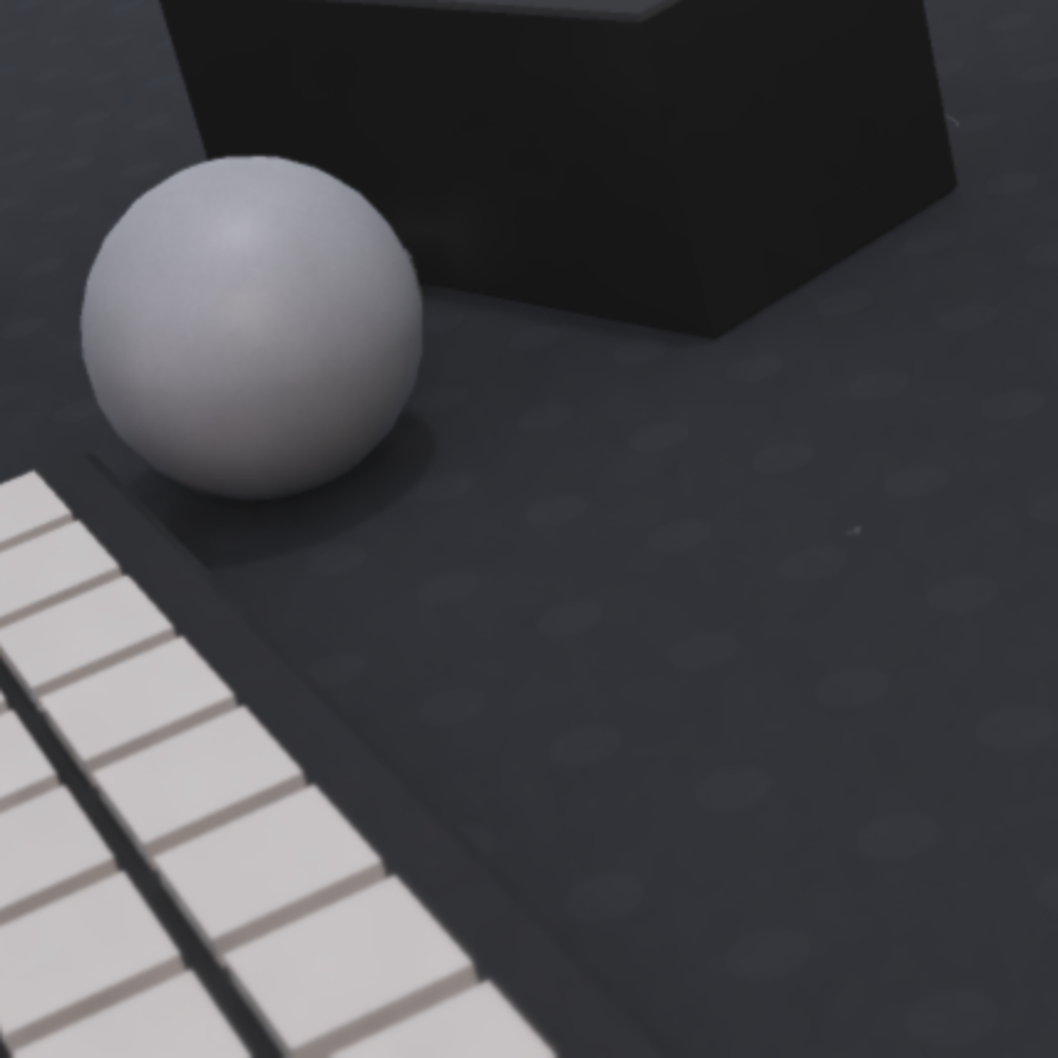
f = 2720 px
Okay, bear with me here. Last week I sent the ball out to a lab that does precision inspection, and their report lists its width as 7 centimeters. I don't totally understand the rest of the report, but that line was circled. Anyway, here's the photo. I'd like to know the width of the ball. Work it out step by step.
Actual size = 7.0 cm, as given
Answer: 7.0 cm
